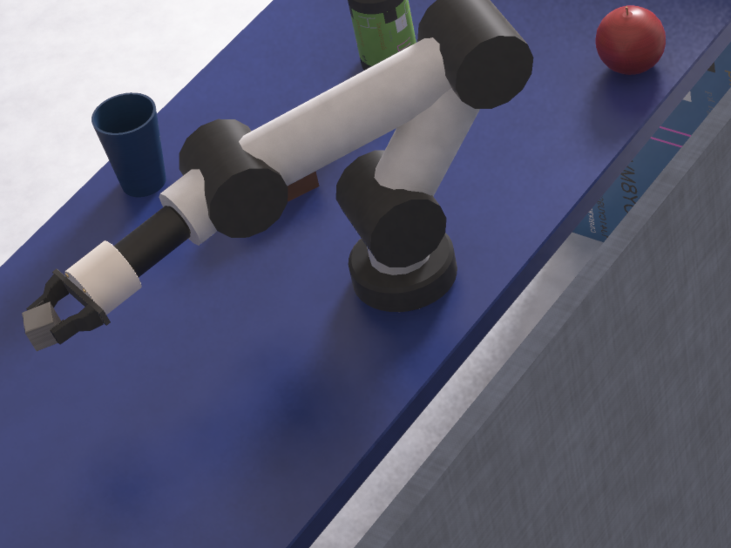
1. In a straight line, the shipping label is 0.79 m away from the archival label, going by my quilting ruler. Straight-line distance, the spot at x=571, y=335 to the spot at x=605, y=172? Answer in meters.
0.7 m
